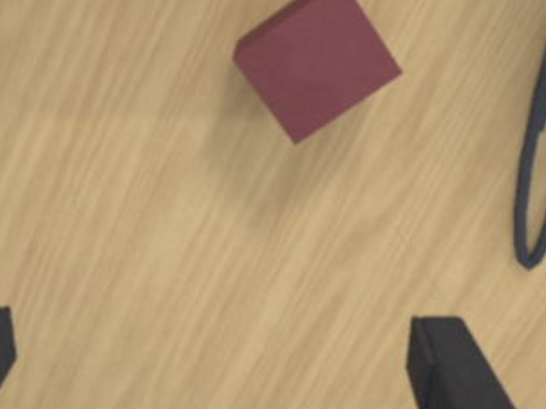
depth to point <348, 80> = 21.1 cm.
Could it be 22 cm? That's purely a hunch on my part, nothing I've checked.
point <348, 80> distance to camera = 21.1 cm.
